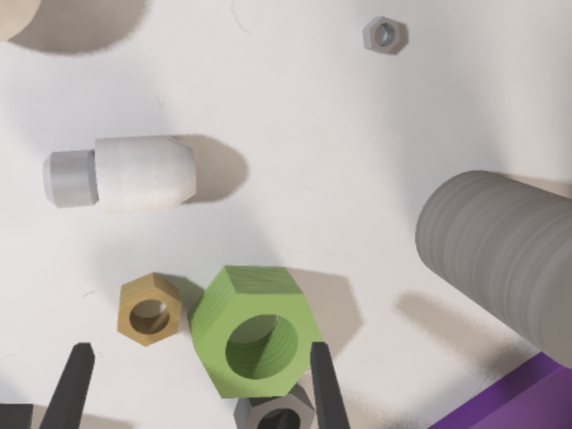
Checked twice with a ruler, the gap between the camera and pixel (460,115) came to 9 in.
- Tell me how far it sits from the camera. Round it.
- 9 in
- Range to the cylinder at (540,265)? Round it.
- 7 in
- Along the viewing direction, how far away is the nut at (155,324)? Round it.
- 8 in
